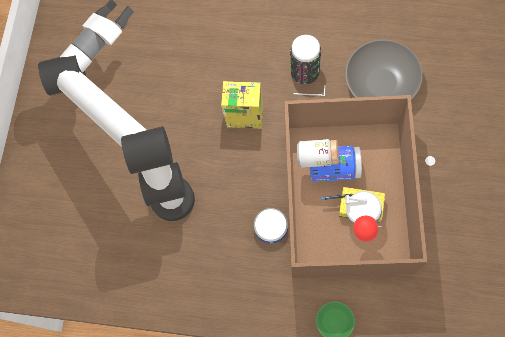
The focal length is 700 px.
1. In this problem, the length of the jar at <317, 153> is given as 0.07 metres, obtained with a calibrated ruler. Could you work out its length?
0.07 metres
